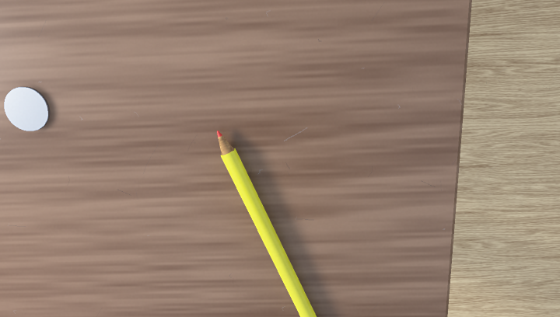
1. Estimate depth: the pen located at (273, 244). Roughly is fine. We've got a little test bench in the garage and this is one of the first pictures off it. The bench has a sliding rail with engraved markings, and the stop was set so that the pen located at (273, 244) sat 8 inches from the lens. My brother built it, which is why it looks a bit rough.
8 inches.
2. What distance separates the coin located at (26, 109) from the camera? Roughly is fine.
Approximately 8 inches.
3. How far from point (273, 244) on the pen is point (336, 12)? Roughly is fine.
Approximately 4 inches.
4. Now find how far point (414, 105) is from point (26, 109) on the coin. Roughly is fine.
Approximately 7 inches.
